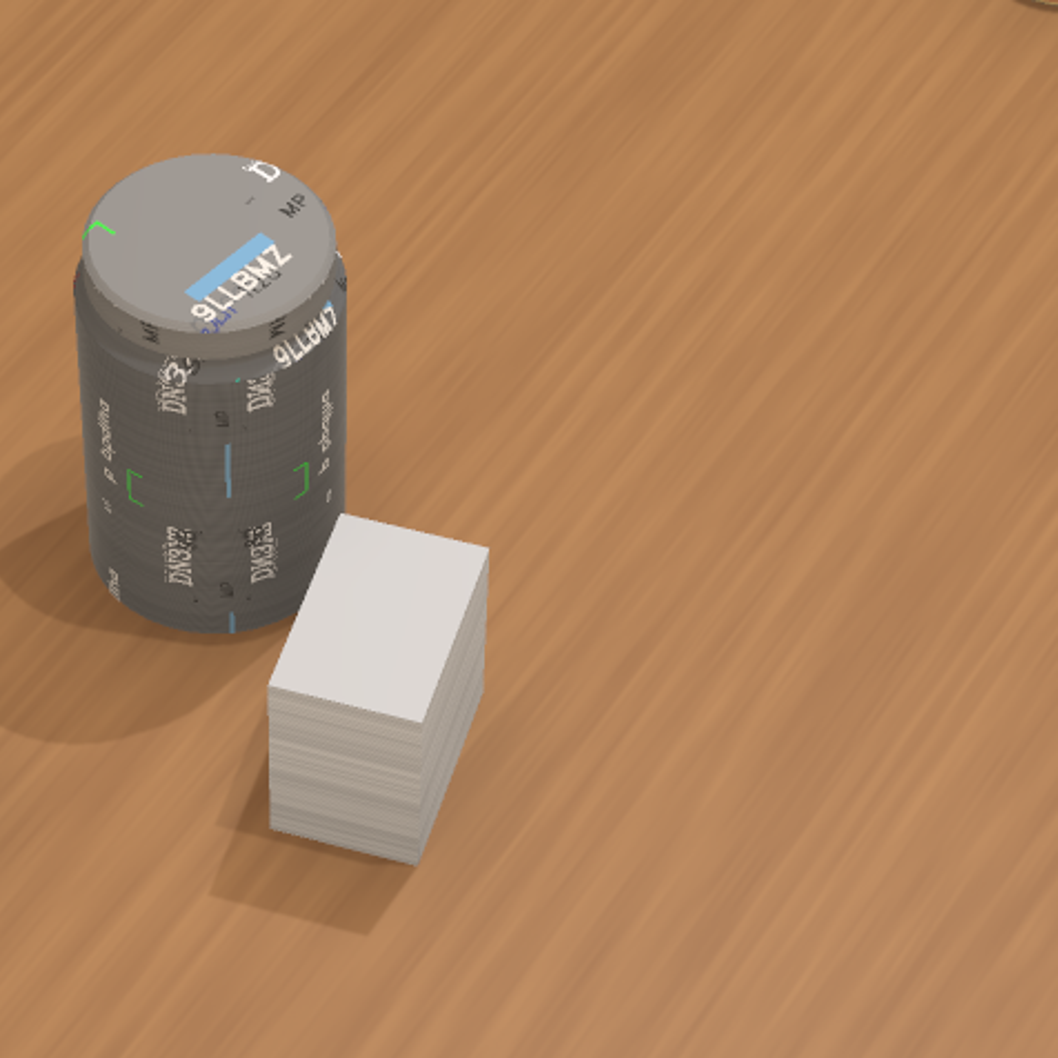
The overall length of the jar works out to 0.152 m.
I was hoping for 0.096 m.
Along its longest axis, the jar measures 0.152 m.
